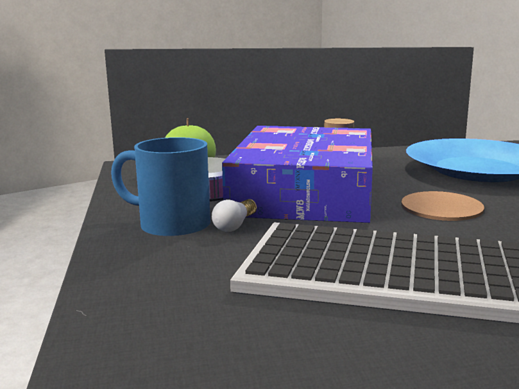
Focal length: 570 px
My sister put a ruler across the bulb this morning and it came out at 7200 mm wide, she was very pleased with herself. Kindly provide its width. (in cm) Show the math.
7200 mm can't be right, so I'll go by the picture.
Distance from the camera ≈ 57.2 cm
Endpoints: (233, 201), (234, 229)
Span in the image = sqrt((234 - 233)^2 + (229 - 201)^2) = 28 px
True span = distance from the camera * span in the image / focal length = 57.2 * 28 / 570 = 2.8 cm
